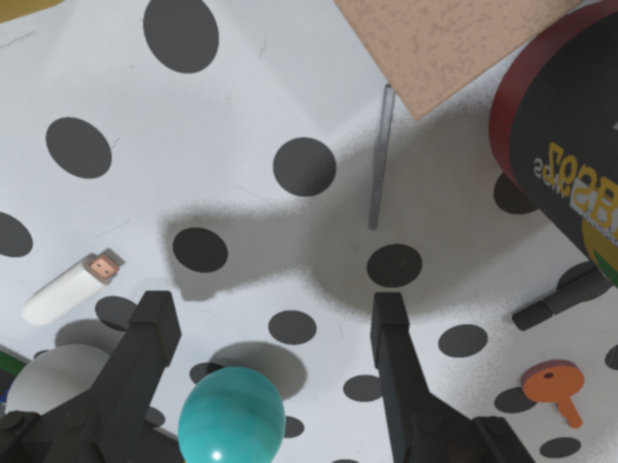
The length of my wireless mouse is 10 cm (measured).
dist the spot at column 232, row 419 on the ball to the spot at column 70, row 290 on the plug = 8 cm.
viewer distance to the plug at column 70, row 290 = 14 cm.
